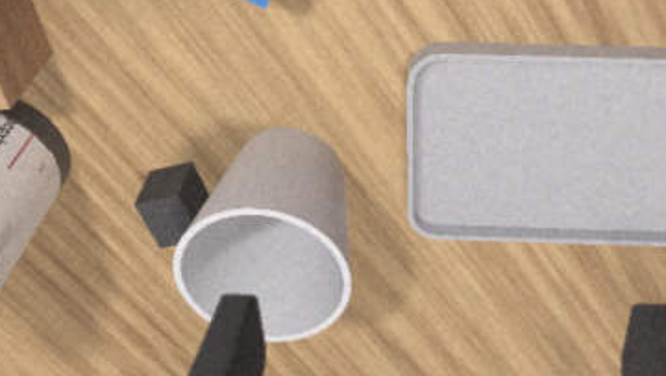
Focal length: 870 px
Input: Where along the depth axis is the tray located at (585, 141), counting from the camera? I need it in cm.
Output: Approximately 39.6 cm.
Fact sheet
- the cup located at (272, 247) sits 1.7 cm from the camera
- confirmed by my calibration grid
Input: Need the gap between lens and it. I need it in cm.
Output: About 42.6 cm, going by the photo. Is 1.7 cm a typo?
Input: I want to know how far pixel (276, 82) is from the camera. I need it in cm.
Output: The depth is 40.2 cm.
